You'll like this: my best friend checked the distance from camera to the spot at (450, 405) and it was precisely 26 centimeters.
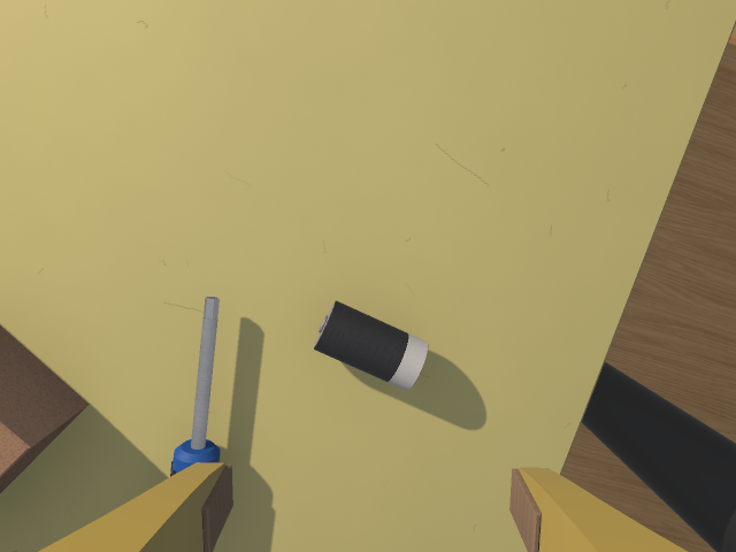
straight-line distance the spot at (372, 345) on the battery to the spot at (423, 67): 13 centimeters
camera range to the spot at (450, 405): 26 centimeters
